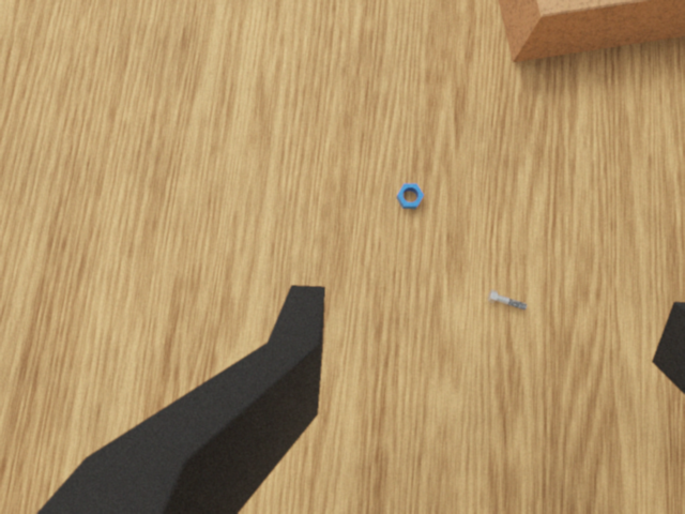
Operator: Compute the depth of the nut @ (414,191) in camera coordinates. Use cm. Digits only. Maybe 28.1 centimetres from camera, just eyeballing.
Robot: 26.5
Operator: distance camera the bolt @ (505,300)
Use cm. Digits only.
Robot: 25.3
